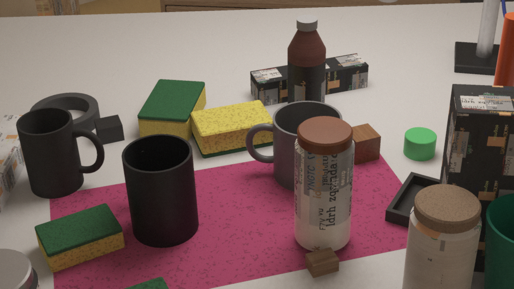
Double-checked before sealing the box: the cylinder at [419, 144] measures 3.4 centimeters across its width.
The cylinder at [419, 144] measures 3.4 centimeters across.
